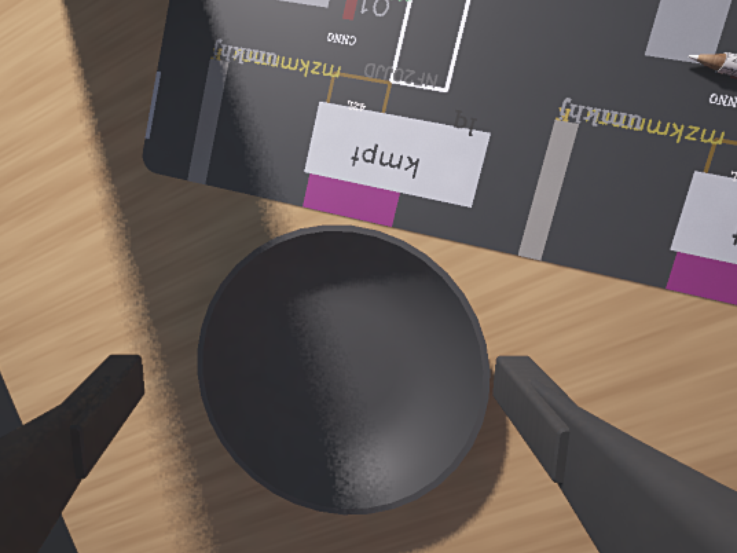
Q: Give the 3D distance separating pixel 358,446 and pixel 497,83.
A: 7.6in
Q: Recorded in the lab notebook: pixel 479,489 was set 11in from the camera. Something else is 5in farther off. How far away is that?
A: 16in
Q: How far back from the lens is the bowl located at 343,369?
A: 10.8in
